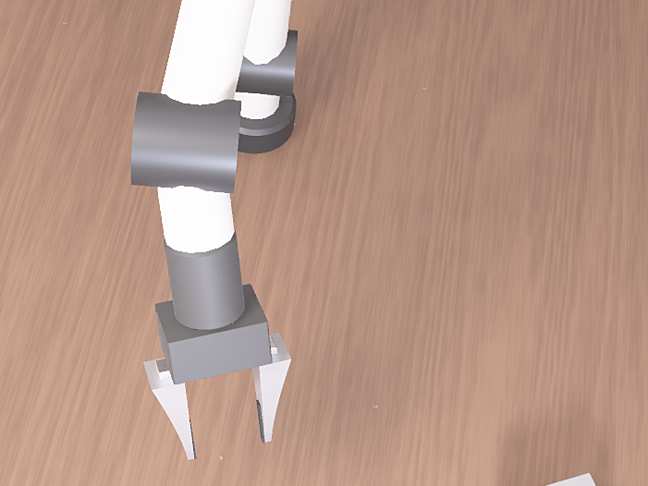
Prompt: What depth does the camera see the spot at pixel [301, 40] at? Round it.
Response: About 149 centimetres.

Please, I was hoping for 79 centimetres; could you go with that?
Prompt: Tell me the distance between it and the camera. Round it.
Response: It's roughly 149 centimetres from the lens.

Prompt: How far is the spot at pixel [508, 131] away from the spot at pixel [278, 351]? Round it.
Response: About 49 centimetres apart.

